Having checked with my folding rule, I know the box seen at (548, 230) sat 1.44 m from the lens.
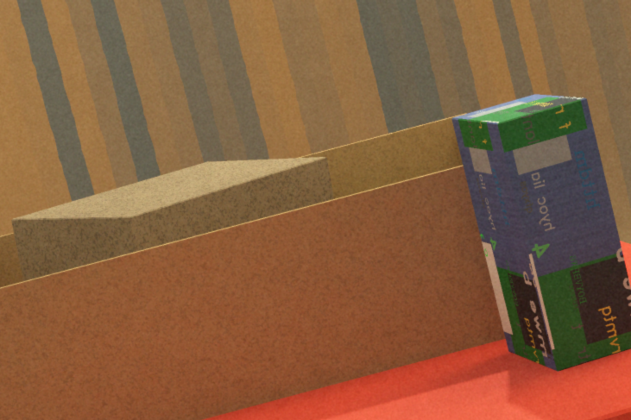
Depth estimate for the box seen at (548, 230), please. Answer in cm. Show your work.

Depth ≈ 144.0 cm (as stated)
Answer: 144.0 cm
